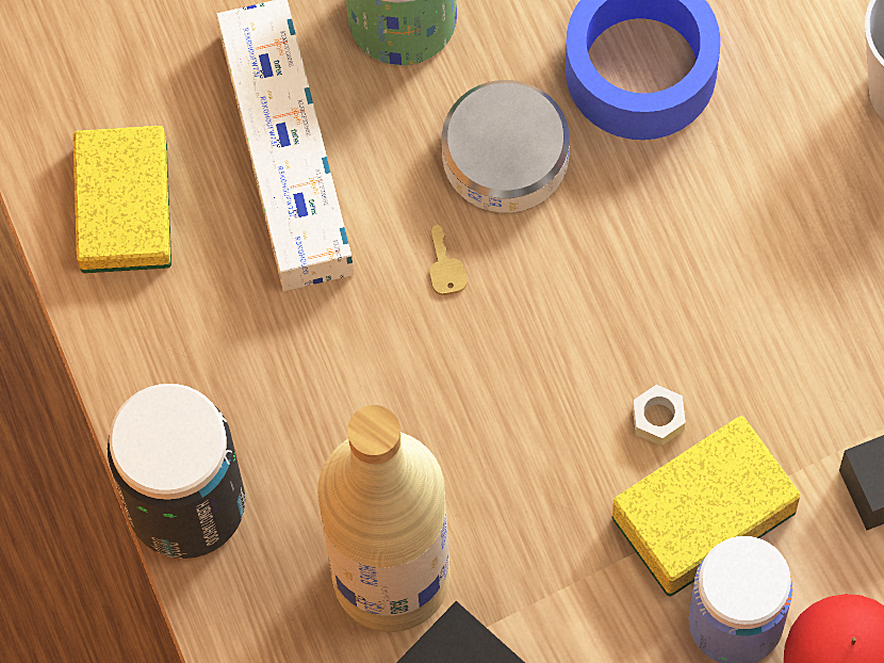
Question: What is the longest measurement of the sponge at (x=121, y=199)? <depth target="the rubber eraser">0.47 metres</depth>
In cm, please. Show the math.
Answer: Distance ≈ 242.4 cm
Edge pixels: (119, 128), (124, 270)
Apparent span = √((124 - 119)² + (270 - 128)²) = 142 px
Focal length ≈ 3660 px
Actual span = distance · apparent span / focal length = 242.4 · 142 / 3660 = 9.4 cm
